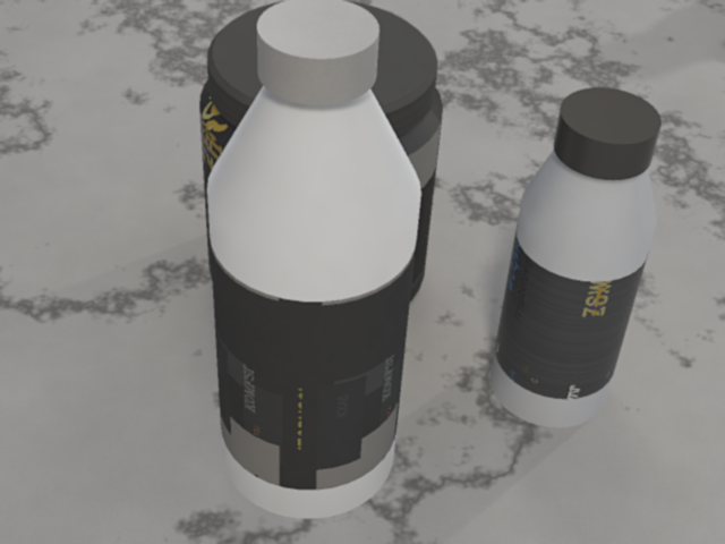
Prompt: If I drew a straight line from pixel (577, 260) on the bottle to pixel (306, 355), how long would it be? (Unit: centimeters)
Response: 9.2

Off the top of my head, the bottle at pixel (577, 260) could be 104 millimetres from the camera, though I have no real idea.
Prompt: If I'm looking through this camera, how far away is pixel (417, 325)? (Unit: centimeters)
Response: 43

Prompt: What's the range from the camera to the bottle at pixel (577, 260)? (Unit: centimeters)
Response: 34.3

